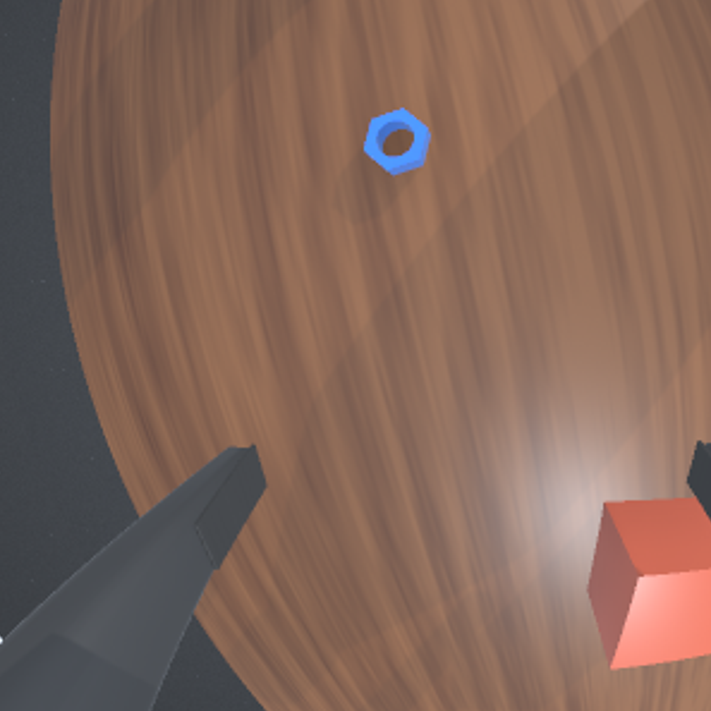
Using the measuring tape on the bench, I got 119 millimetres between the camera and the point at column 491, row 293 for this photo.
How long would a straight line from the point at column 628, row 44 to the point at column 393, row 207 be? ~89 millimetres
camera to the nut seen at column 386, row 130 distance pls ~114 millimetres
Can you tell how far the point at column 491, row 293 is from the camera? 119 millimetres
